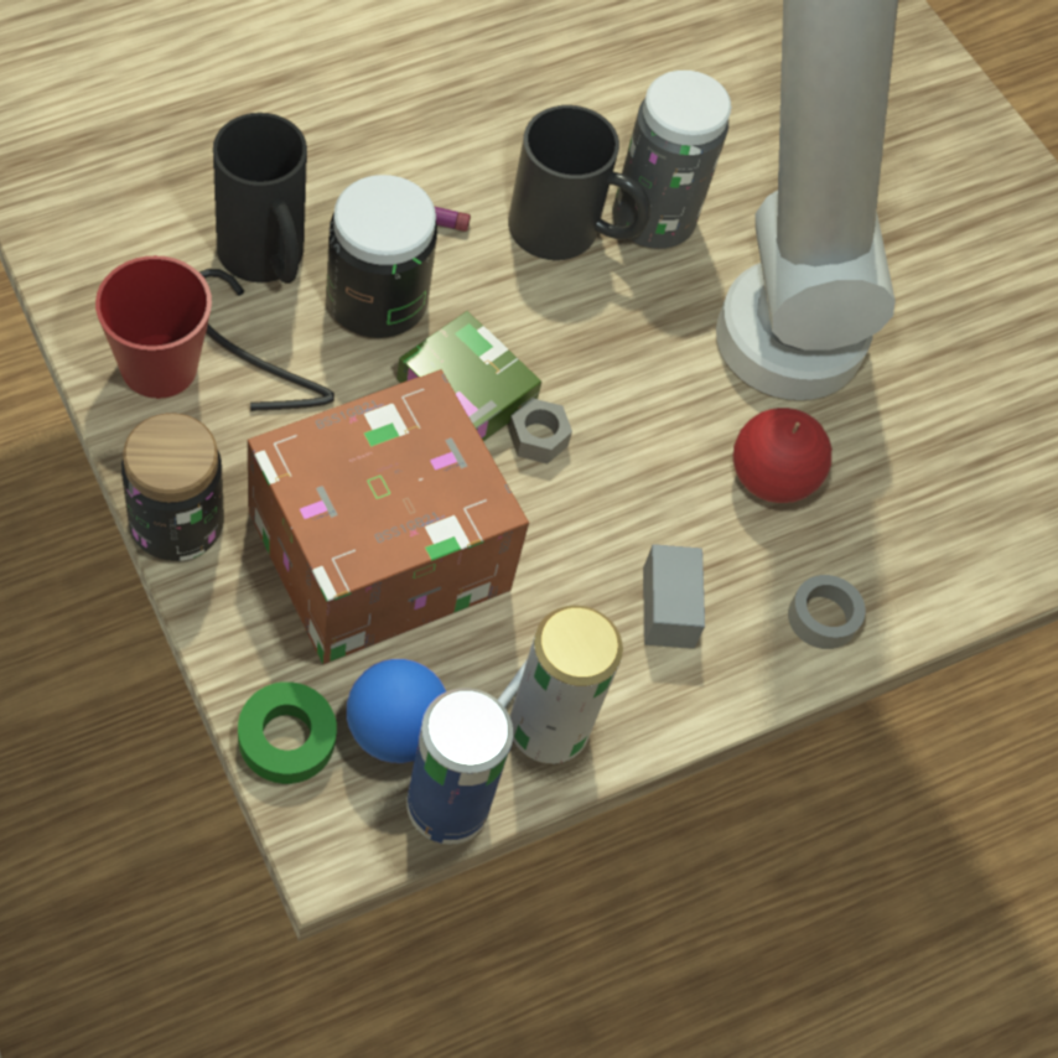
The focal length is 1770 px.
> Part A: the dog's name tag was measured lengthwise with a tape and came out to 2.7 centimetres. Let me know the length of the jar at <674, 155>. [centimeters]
13.8 centimetres
